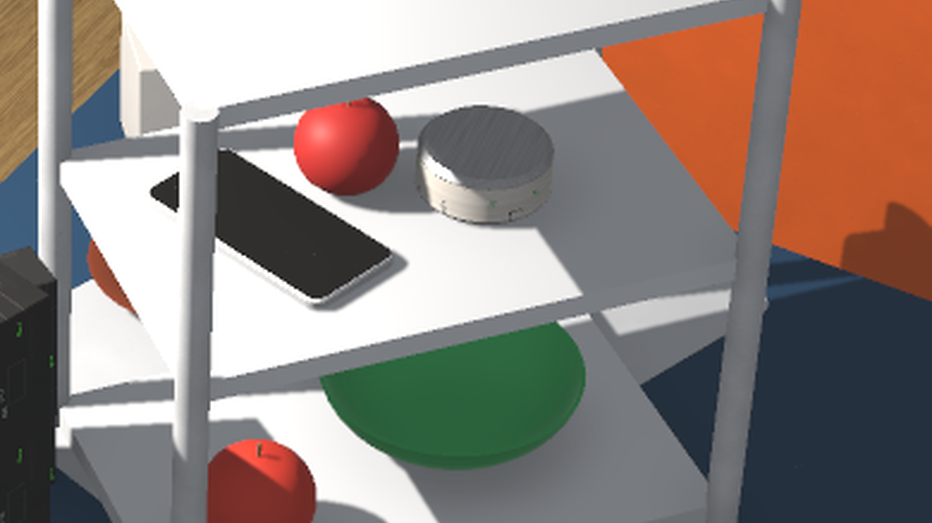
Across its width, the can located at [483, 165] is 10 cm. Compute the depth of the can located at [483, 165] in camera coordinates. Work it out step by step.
Real size = 10.0 cm (given)
Endpoints: (417, 164), (550, 164)
Size in pixels = 550 − 417 = 133 px
Focal length ≈ 4580 px
Depth = focal length × real size / size in pixels = 4580 × 10.0 / 133 = 344.4 cm
